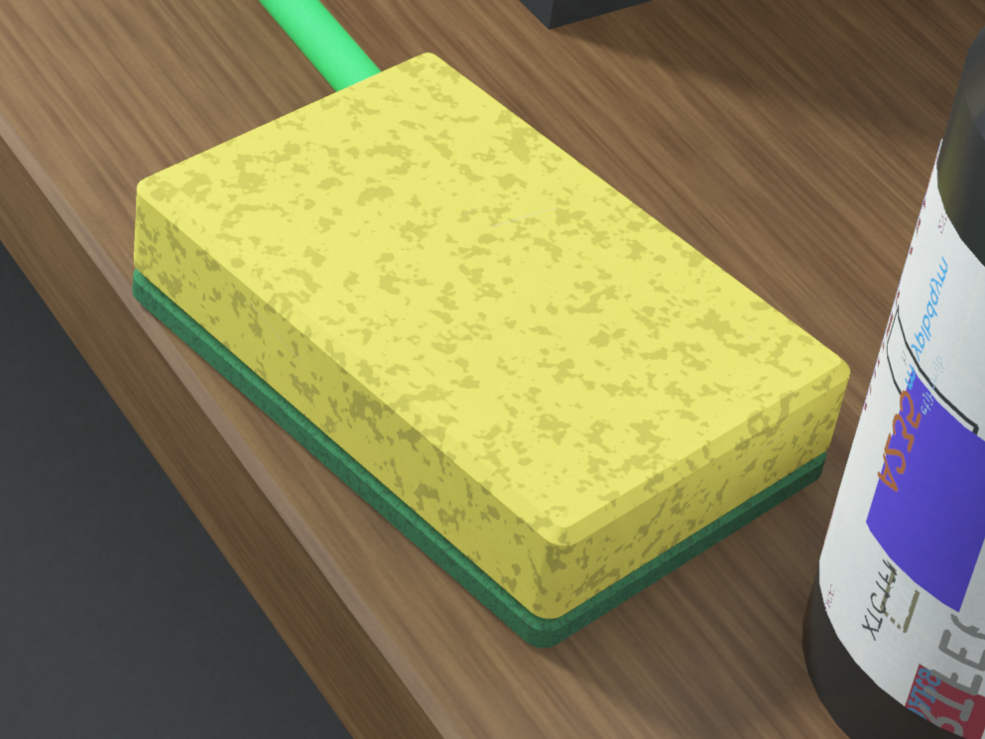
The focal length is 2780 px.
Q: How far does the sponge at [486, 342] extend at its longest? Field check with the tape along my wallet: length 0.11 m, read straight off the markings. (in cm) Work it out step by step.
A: Distance from the camera: about 47.8 cm
Opposite edges: (259, 127), (725, 537)
Apparent size = sqrt((725 - 259)^2 + (537 - 127)^2) = 621 px
Real size = distance from the camera * apparent size / focal length = 47.8 * 621 / 2780 = 10.7 cm
